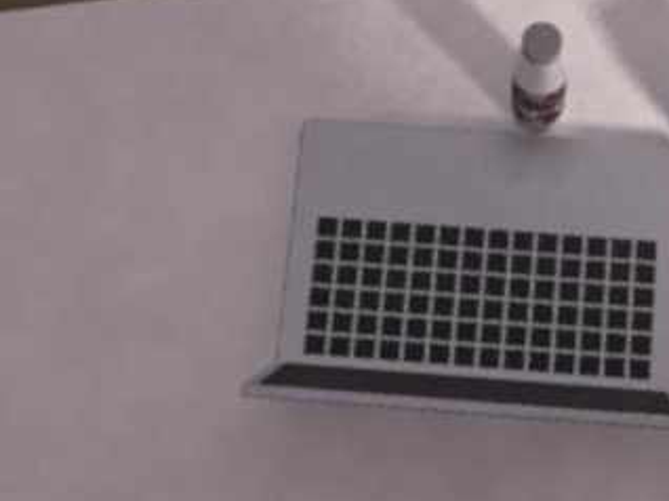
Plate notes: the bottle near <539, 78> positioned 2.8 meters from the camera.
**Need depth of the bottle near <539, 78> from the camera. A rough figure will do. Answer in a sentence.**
In camera coordinates, the bottle near <539, 78> has a depth of 2.8 meters.

